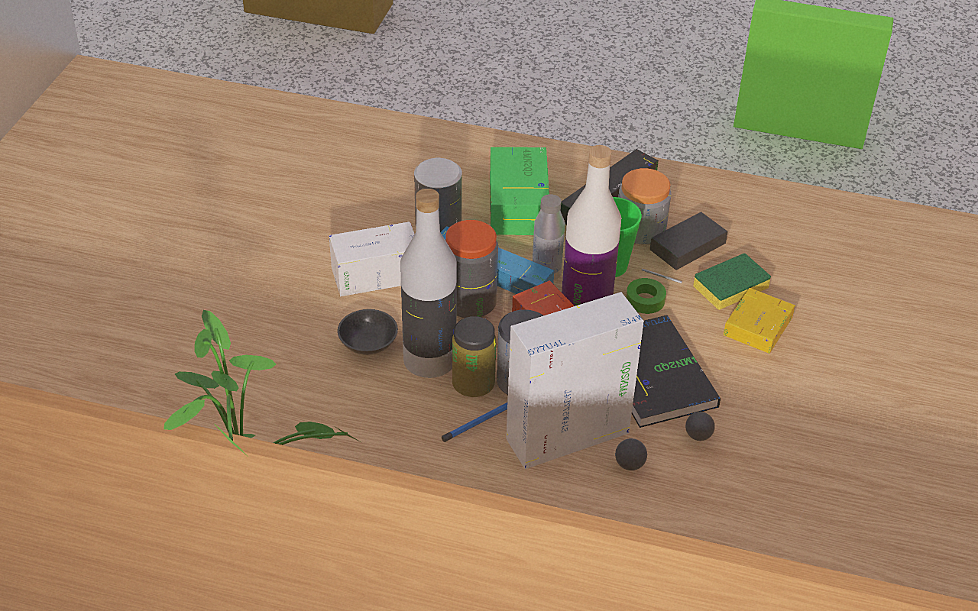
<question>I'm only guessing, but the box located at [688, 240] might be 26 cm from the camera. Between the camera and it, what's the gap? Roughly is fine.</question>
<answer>218 cm</answer>
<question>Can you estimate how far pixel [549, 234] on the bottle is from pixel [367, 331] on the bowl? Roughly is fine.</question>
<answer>31 cm</answer>
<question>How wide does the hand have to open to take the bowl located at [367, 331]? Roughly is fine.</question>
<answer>9 cm</answer>
